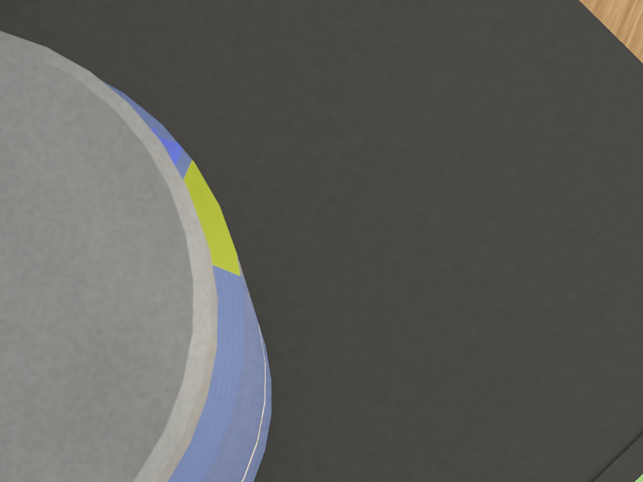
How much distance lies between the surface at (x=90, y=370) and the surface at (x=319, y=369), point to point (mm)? 128mm.
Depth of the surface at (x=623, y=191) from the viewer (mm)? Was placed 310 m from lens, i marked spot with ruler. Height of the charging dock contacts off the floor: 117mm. It looks closer to 310mm, so I'd double-check that 310 m.
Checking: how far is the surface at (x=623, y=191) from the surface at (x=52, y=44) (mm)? 123mm.
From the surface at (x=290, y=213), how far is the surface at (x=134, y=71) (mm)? 45mm.
